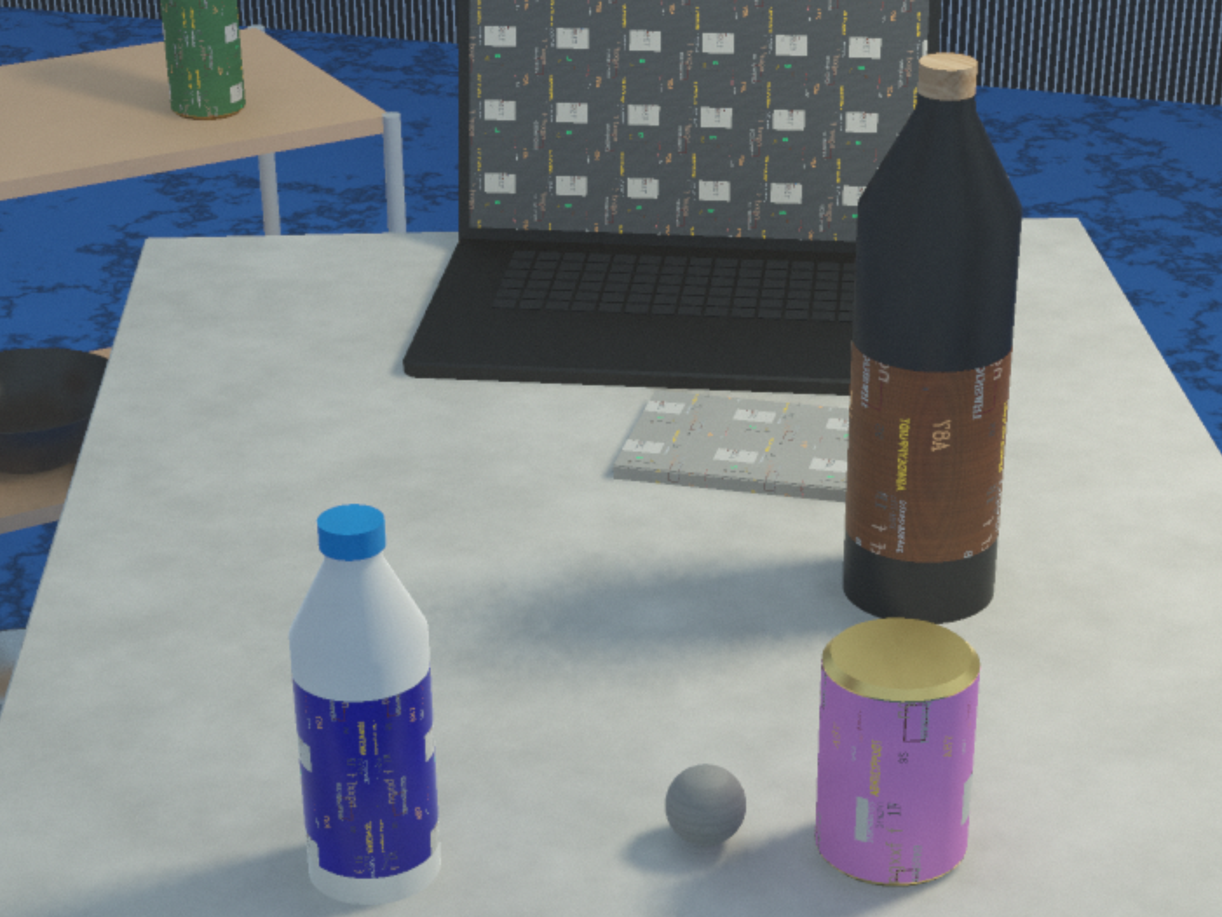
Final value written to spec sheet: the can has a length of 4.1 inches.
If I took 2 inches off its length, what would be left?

2.1 inches.

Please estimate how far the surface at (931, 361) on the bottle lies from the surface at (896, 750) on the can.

~8.8 inches.

